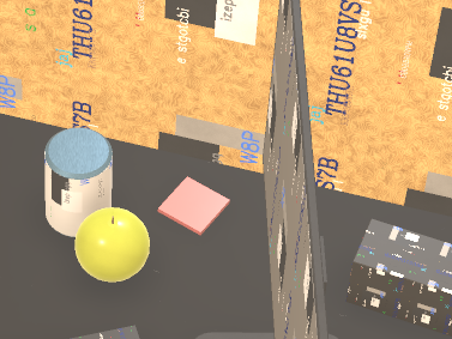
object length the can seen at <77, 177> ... 11 cm
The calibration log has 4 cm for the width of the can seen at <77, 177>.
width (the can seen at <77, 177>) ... 4 cm
